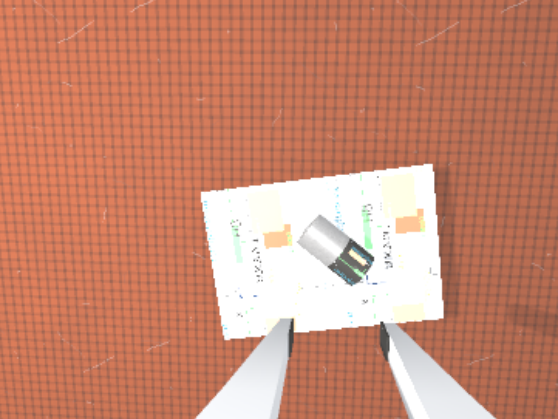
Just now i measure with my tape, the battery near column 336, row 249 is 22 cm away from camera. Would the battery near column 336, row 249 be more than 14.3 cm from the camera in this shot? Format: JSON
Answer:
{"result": true}
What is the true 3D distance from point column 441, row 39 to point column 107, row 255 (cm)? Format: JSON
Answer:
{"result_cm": 29.8}
